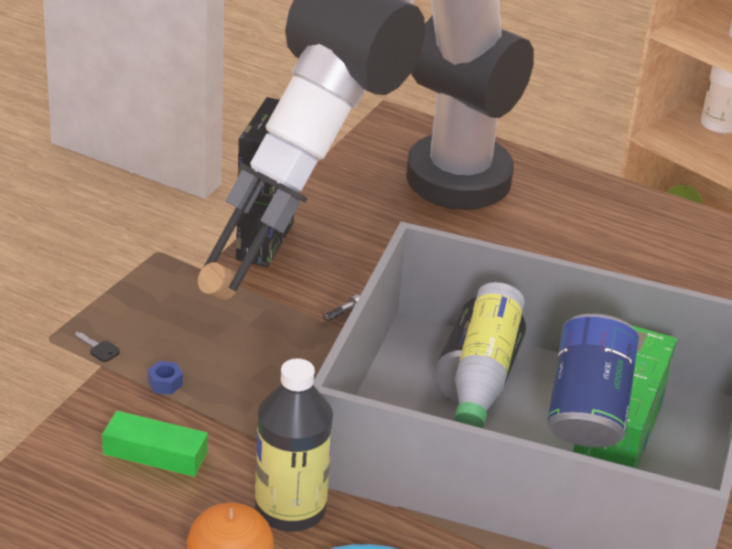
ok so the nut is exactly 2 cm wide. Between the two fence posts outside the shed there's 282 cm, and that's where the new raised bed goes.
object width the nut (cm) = 2
